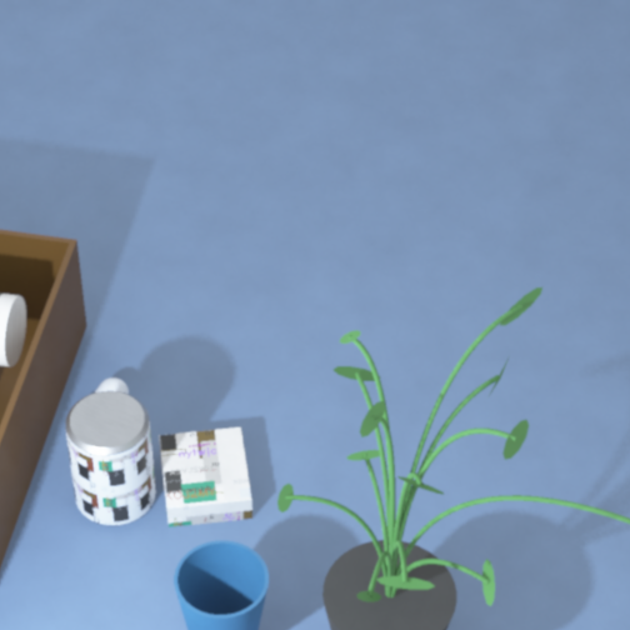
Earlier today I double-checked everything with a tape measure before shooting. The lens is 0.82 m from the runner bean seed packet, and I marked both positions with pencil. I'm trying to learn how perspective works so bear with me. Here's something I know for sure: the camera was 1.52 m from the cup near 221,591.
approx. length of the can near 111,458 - 0.12 m
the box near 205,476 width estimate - 0.07 m
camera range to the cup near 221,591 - 1.52 m
